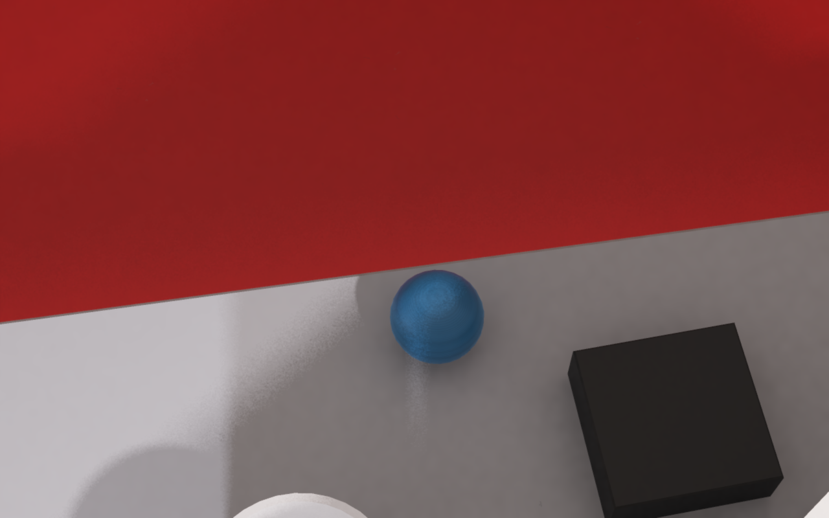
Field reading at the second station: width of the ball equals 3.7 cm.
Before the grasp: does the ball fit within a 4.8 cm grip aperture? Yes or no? yes
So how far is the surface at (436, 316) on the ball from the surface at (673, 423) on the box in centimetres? Straight line: 10 cm.
